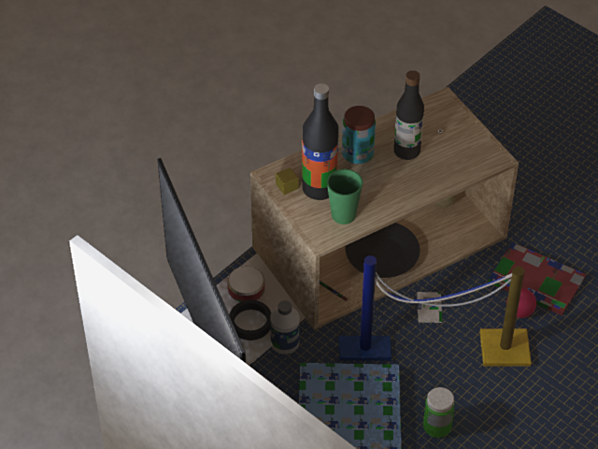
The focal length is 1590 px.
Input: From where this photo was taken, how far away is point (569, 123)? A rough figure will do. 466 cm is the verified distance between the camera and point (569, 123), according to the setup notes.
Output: 466 cm
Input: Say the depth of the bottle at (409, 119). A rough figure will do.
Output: about 403 cm
